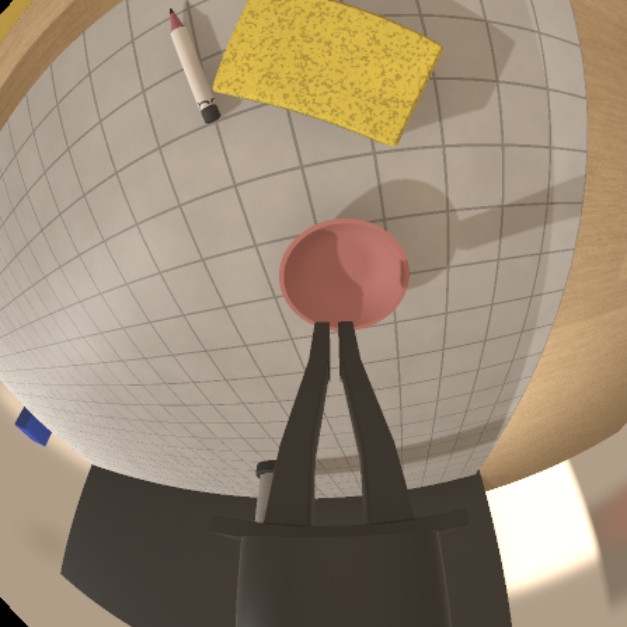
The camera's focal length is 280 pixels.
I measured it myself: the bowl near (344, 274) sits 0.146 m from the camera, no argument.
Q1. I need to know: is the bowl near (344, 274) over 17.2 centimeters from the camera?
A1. No.

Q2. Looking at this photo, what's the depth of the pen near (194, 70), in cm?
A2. 8 centimeters.

